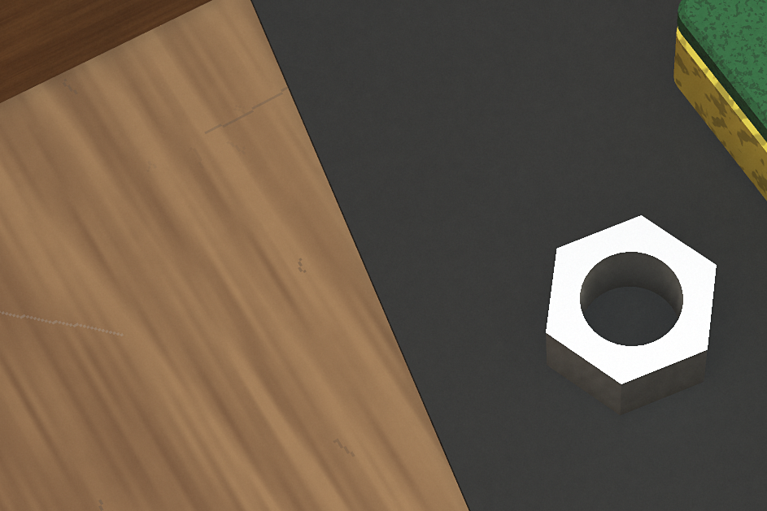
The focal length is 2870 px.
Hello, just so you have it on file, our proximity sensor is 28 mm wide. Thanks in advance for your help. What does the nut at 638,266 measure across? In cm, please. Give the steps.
Distance ≈ 45.5 cm
Opposite edges: (549, 306), (709, 323)
Apparent size = sqrt((709 - 549)^2 + (323 - 306)^2) = 161 px
True size = distance * apparent size / focal length = 45.5 * 161 / 2870 = 2.6 cm
